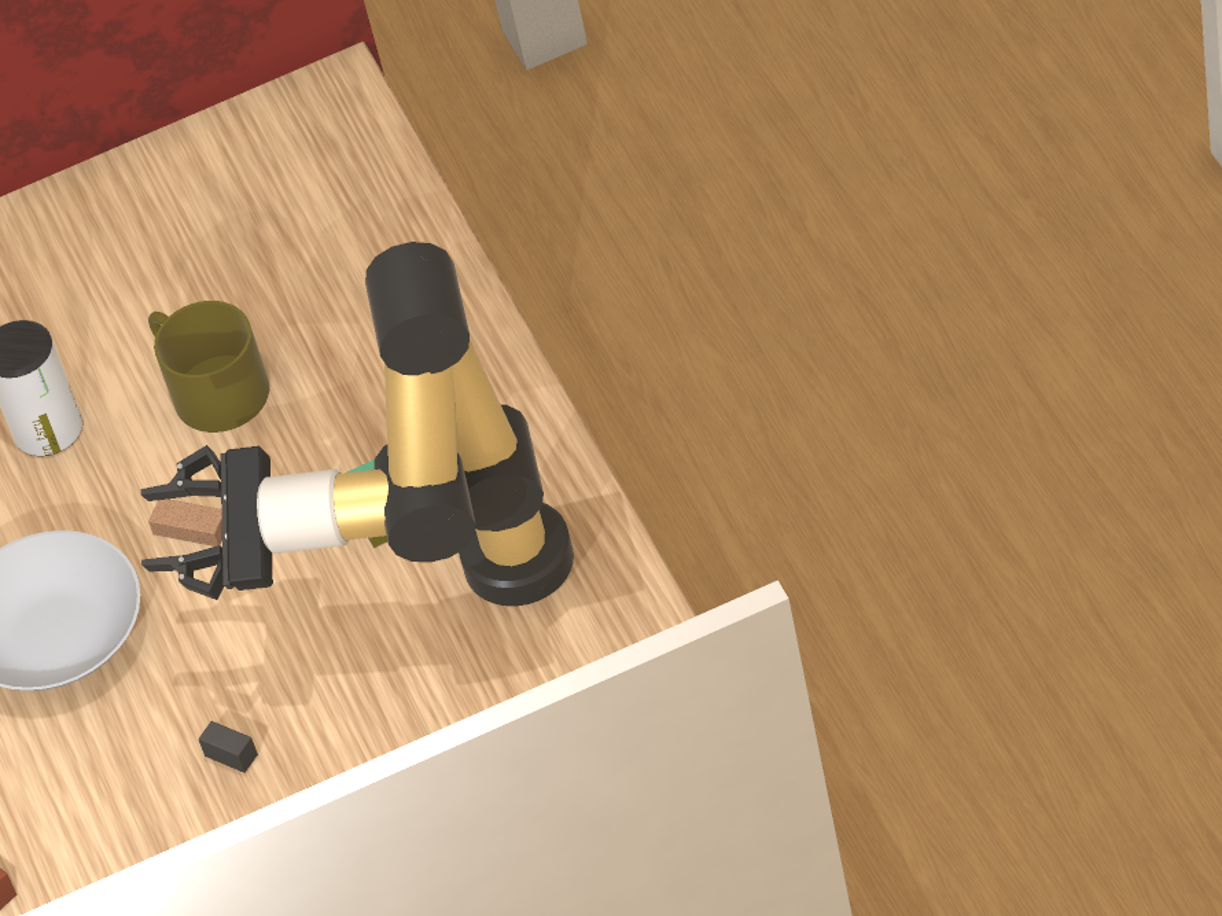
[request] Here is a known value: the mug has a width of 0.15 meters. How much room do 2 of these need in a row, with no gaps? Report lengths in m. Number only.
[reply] 0.3
